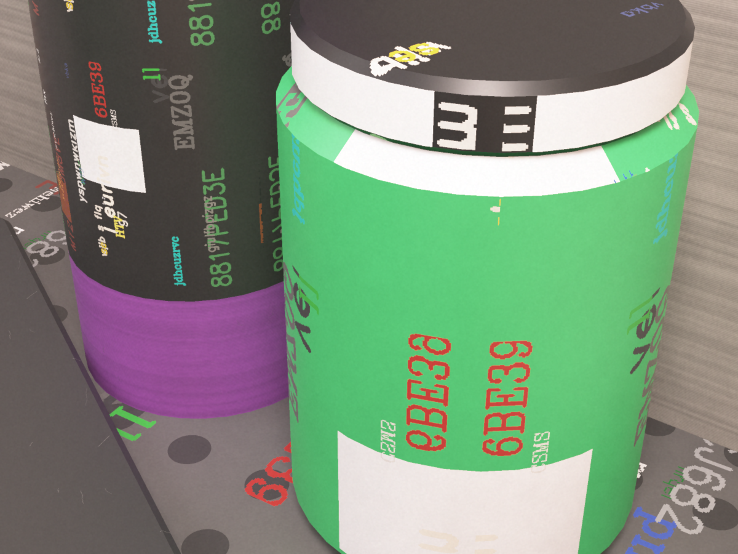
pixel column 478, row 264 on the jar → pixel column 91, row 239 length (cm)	12.8
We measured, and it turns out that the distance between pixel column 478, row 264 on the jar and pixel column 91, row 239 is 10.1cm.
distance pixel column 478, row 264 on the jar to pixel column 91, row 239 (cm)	10.1
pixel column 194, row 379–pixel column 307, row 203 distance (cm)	8.1
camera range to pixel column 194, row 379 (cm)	25.5
